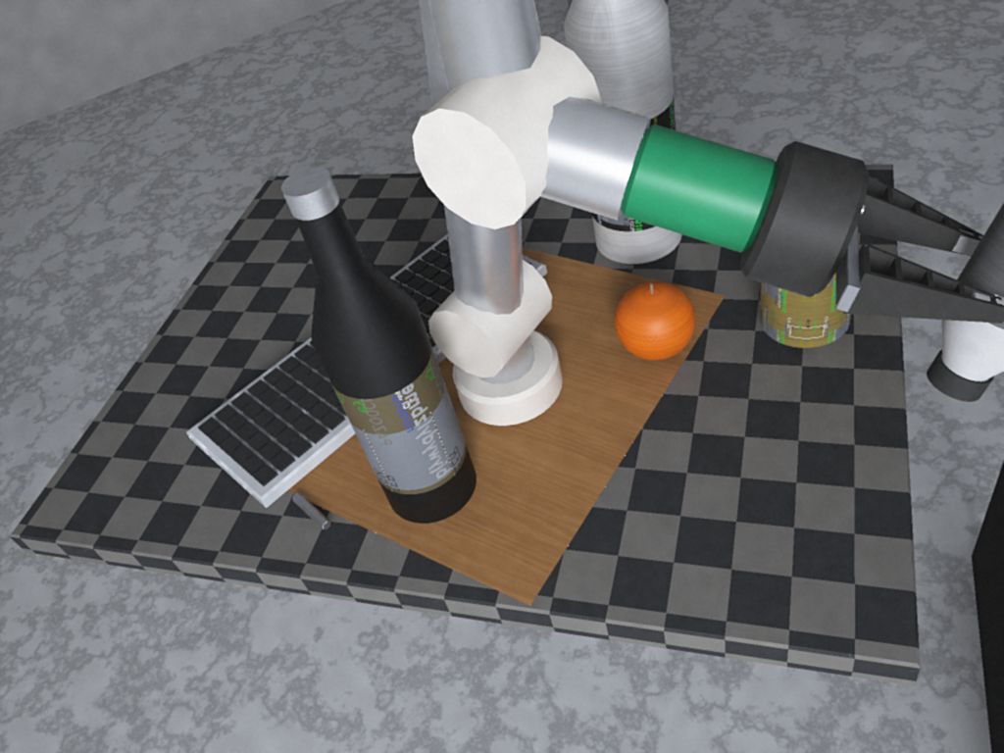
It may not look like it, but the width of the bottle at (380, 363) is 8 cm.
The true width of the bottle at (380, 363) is 8 cm.
